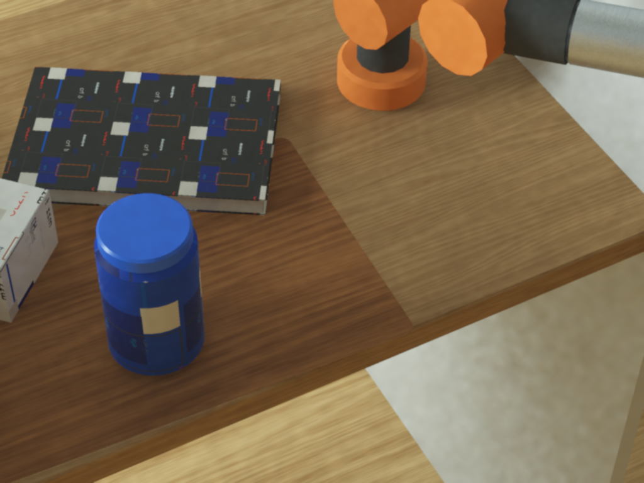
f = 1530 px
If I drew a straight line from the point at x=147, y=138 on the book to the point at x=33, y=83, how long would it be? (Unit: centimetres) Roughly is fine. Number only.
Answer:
14
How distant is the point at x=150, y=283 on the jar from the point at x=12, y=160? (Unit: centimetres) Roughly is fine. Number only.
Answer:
29
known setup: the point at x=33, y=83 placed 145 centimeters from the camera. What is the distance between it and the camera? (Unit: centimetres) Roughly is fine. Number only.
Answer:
145
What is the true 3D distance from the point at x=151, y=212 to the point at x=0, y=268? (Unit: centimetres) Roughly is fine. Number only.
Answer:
15
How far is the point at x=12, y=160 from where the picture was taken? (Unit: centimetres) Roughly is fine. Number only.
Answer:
138
